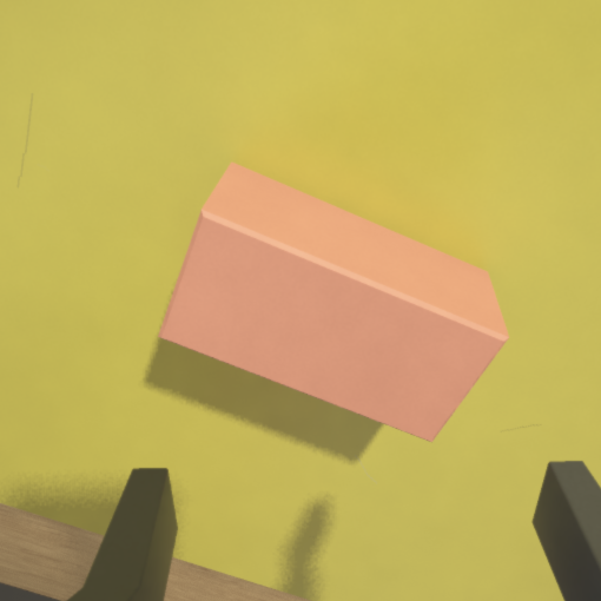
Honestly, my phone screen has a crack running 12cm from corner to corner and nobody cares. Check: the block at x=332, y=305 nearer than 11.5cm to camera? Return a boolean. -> false
